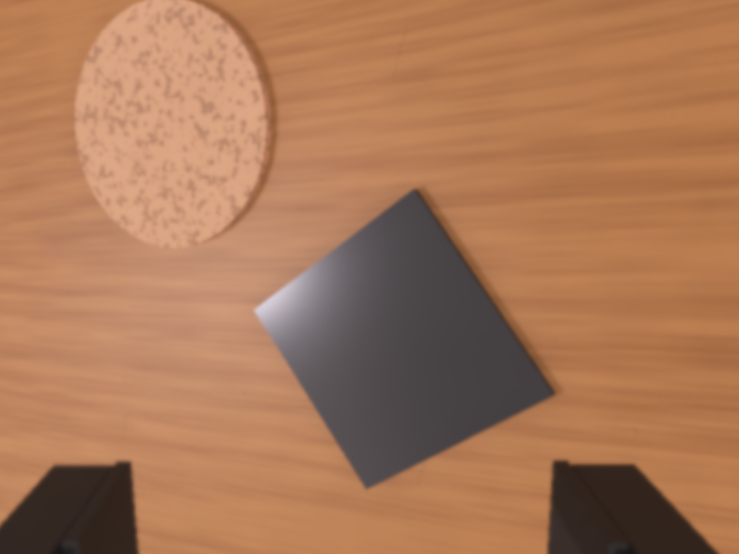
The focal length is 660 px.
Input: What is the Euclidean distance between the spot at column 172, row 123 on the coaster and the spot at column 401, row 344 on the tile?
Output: 13 cm or so.
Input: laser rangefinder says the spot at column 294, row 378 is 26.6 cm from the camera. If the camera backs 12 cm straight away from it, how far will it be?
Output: Going by the figure you gave, it's 38.6 cm.
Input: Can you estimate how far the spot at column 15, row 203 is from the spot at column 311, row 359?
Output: It comes to 17.8 cm.
